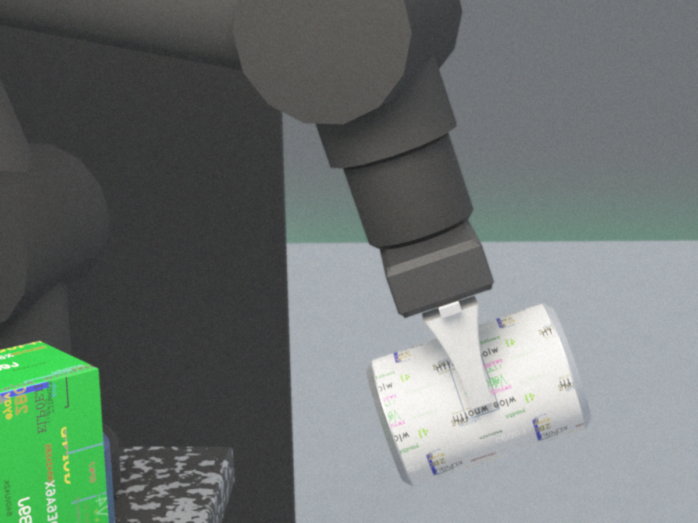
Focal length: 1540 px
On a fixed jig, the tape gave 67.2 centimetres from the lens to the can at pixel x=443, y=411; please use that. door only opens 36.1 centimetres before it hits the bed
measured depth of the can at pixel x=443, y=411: 67.2 centimetres
